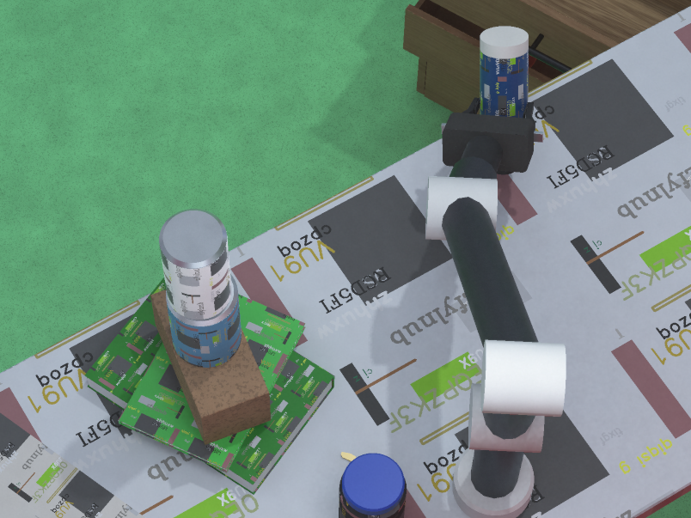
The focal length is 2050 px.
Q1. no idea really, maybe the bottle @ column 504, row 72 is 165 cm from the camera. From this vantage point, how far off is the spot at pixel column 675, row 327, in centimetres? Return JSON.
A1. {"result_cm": 233}

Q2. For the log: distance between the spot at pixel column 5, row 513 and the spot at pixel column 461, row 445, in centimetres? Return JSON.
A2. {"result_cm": 50}

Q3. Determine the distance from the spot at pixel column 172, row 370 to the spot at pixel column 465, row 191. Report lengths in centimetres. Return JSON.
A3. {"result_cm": 39}

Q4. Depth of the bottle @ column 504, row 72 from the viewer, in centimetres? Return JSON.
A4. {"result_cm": 231}

